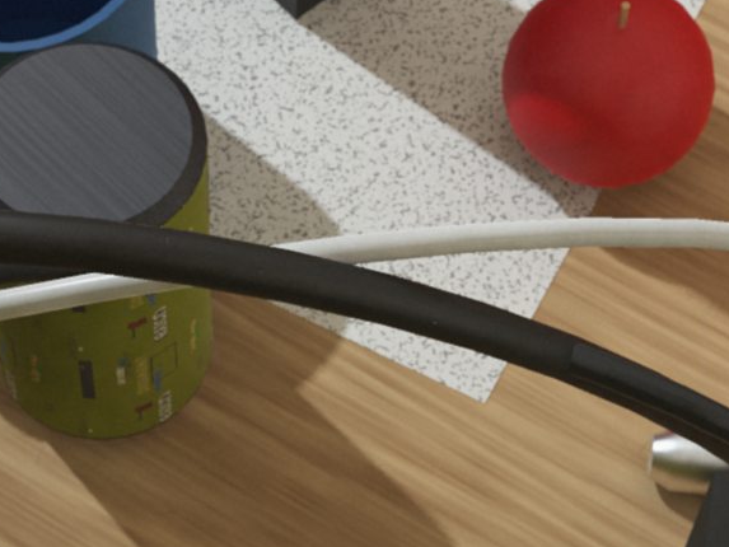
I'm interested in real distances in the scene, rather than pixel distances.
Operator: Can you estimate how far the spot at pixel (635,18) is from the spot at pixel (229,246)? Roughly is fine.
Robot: 36 centimeters.
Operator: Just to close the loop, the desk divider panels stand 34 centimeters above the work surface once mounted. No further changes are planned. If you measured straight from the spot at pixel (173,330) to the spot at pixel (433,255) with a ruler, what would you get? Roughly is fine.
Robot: 27 centimeters.
